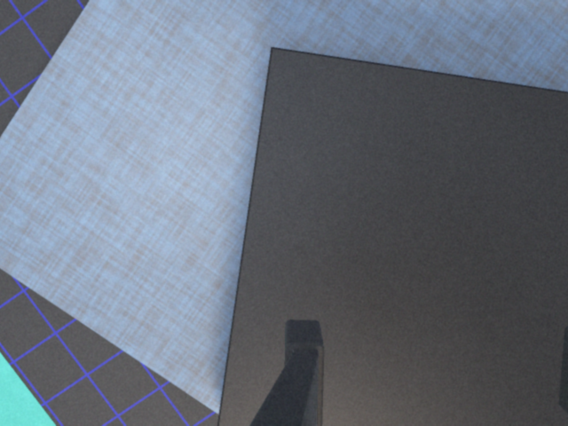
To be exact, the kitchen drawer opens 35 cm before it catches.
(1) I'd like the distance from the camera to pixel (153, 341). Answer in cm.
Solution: 28.7cm
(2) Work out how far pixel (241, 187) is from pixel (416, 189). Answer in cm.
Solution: 7.9cm
